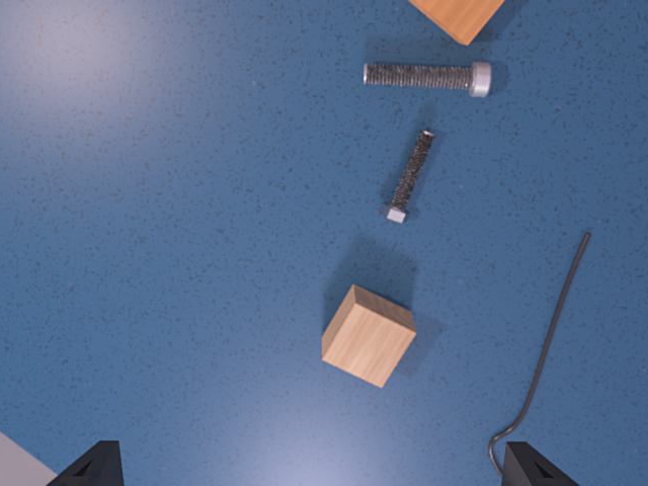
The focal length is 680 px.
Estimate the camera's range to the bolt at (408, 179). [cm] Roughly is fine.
Somewhere near 40 cm.
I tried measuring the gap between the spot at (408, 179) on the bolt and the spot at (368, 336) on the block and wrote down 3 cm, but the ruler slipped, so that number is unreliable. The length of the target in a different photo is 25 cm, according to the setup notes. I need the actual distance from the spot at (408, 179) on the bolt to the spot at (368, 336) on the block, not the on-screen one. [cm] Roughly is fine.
roughly 10 cm
